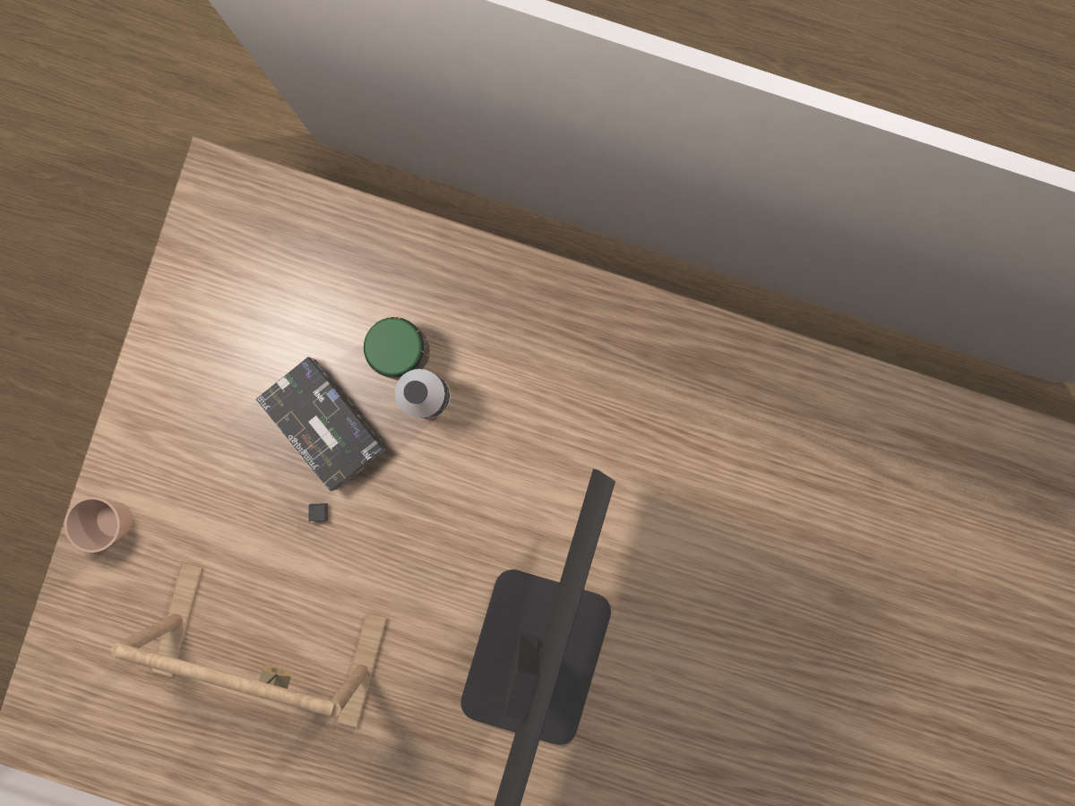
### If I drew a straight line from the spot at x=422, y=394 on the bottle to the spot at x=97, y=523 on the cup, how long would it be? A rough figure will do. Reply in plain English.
It comes to 0.5 metres.

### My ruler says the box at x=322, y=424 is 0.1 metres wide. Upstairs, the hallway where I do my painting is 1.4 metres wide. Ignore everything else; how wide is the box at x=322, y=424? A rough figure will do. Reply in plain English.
0.1 metres wide.

